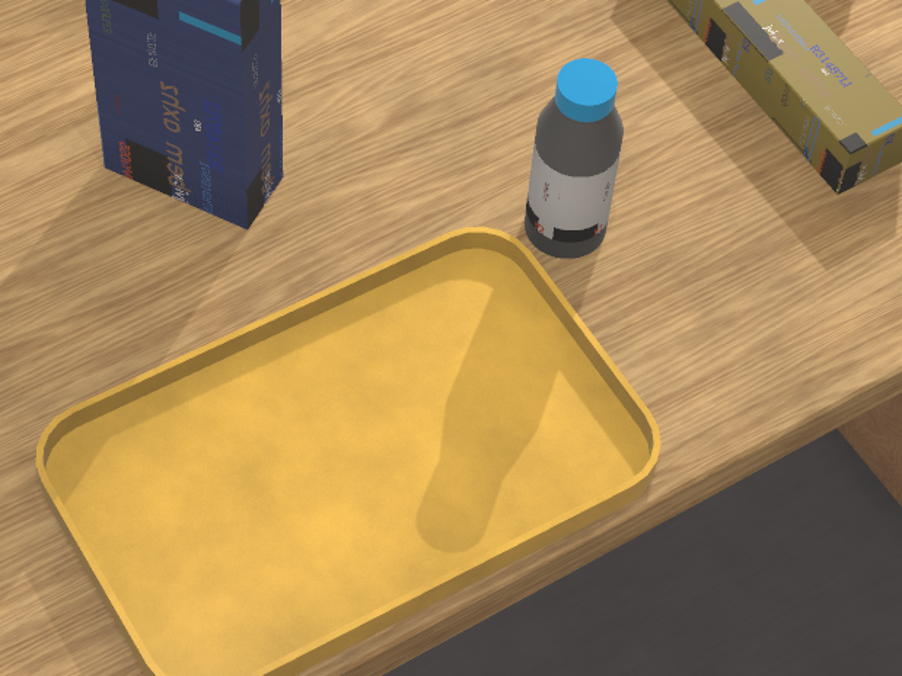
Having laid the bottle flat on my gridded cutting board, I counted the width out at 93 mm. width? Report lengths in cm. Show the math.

Actual size = 9.3 cm, as given
No estimate is needed, so the answer is 9.3 cm.
